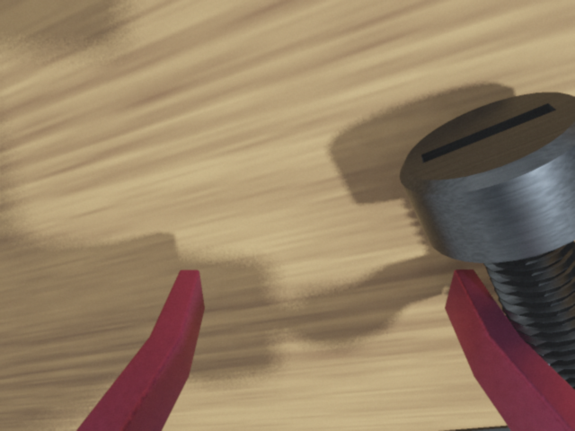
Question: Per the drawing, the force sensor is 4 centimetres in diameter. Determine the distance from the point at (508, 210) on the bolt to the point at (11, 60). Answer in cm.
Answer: Approx. 13 centimetres

